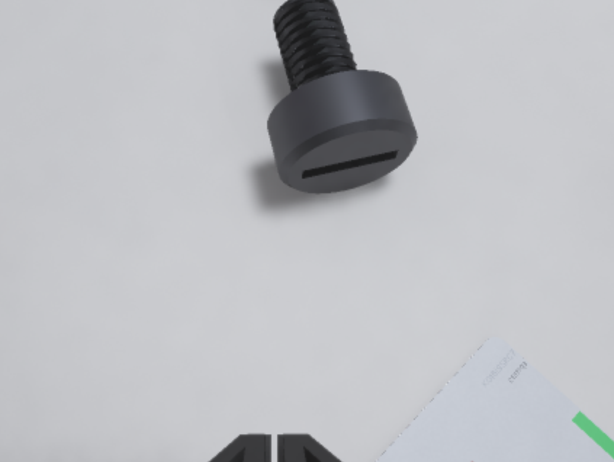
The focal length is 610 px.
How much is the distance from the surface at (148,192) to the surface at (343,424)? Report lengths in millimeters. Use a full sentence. Measured point to point, the surface at (148,192) and the surface at (343,424) are 86 mm apart.
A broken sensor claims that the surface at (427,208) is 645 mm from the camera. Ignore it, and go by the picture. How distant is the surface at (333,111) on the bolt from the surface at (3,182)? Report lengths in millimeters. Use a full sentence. The Euclidean distance from the surface at (333,111) on the bolt to the surface at (3,182) measures 105 mm.
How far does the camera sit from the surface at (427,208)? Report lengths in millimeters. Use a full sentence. The surface at (427,208) sits 180 mm from the camera.
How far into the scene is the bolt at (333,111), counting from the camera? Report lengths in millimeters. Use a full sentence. The distance from the camera to the bolt at (333,111) is 147 mm.
